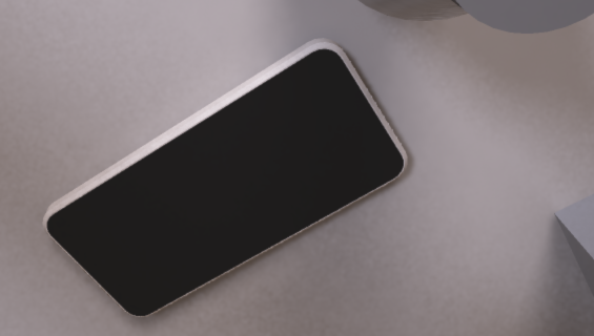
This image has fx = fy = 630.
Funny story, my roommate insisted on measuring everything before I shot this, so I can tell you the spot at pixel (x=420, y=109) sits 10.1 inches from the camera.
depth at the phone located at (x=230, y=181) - 10 inches
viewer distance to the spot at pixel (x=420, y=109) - 10.1 inches
